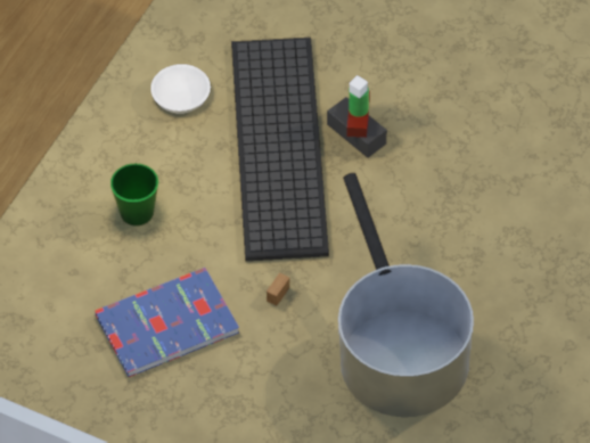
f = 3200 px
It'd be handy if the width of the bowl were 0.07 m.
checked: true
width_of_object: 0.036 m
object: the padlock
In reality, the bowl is 0.09 m wide.
